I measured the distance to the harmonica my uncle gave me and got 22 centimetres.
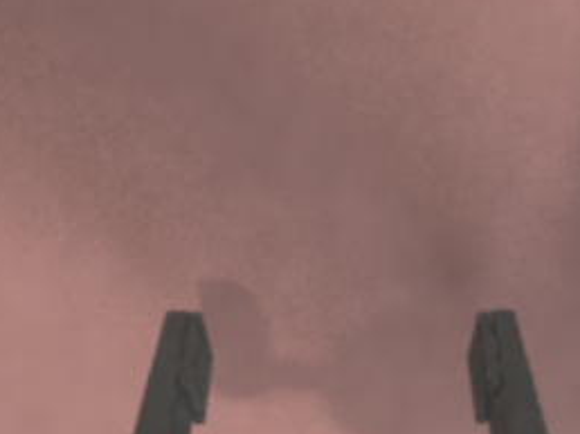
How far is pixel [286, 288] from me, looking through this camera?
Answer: 13.9 centimetres
